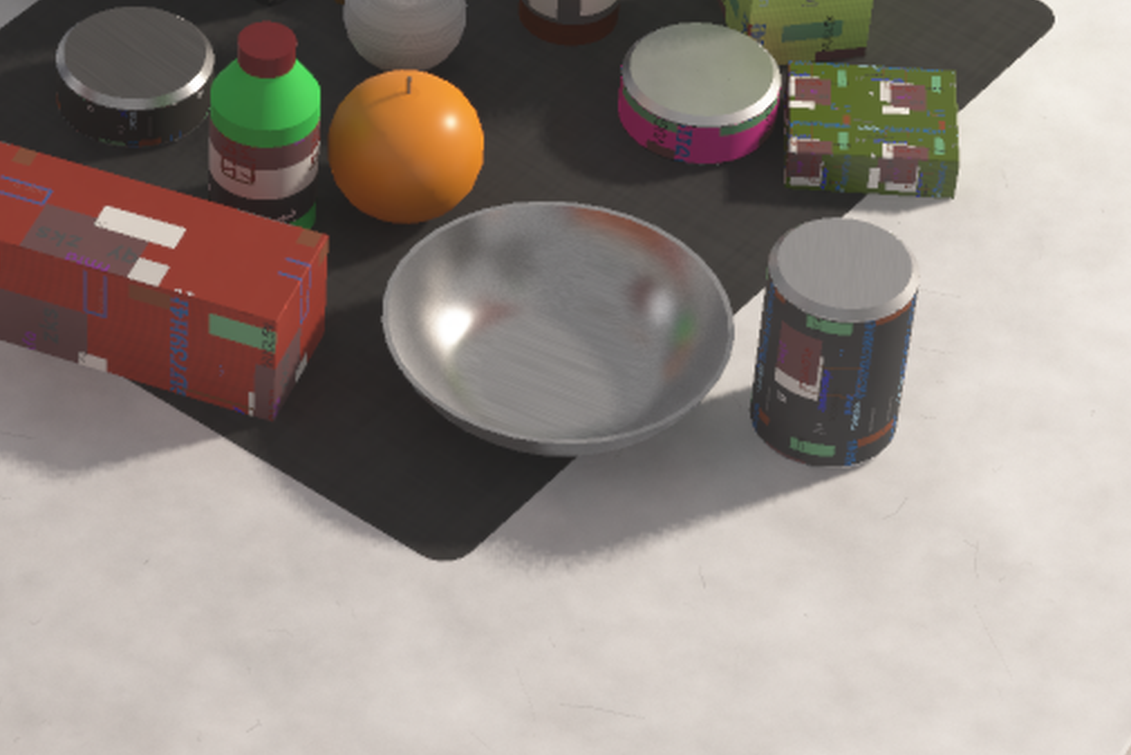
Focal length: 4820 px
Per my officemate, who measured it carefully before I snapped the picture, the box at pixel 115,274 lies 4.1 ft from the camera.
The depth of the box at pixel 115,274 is 4.1 ft.
